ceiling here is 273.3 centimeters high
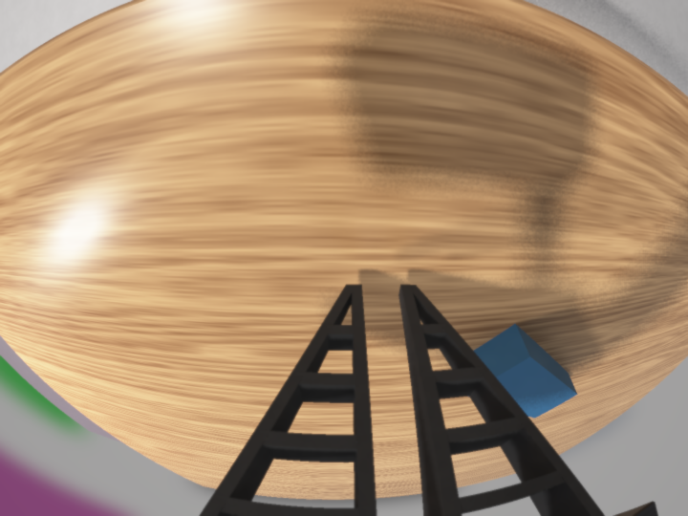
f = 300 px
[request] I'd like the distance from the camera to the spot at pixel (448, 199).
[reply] 8.7 centimeters
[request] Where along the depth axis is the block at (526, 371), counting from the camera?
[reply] 12.2 centimeters
